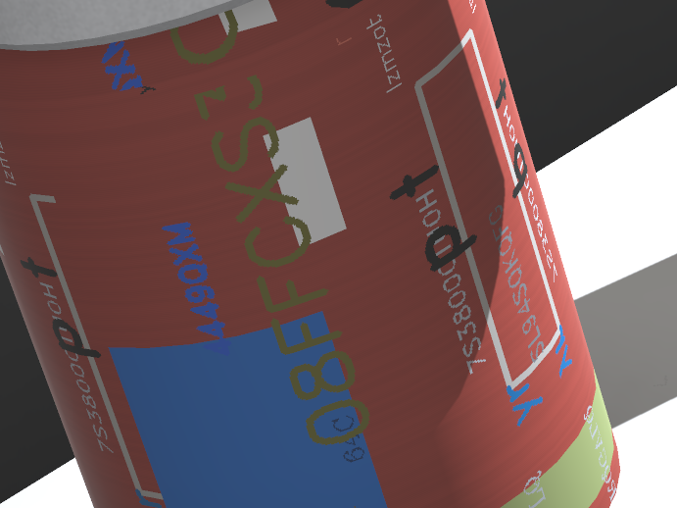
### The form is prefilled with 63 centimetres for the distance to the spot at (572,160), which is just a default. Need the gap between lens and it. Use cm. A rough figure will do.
Depth: 66 centimetres.

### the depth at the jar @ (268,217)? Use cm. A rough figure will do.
Estimated at 48 centimetres.

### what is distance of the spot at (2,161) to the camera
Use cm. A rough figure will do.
About 49 centimetres.

